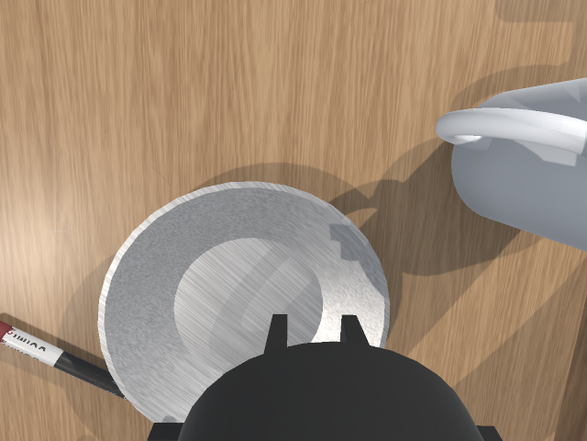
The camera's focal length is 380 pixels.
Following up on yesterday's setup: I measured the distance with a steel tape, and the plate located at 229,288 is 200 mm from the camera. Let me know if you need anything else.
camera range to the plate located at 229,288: 200 mm
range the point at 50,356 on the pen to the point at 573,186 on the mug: 242 mm
